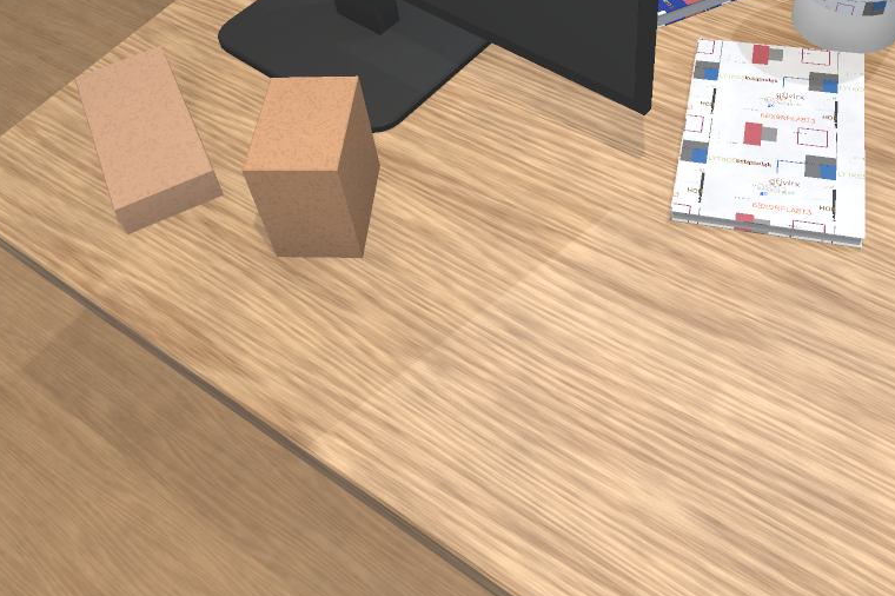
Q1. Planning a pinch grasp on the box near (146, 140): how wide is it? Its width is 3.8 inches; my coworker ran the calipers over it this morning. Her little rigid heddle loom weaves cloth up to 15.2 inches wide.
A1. 3.8 inches.

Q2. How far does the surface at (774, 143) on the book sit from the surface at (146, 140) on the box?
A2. 23.8 inches.

